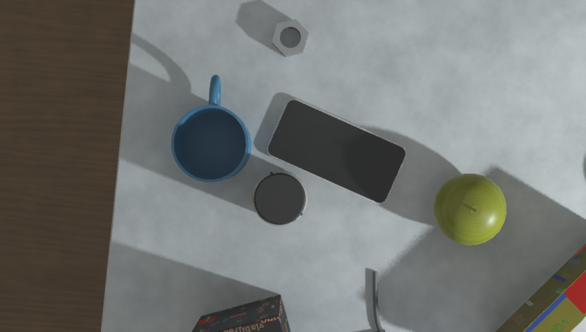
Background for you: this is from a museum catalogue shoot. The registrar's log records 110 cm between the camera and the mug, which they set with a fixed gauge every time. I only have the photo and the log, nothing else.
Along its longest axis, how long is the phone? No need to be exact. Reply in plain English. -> 14 cm.
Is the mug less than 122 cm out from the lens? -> Yep.
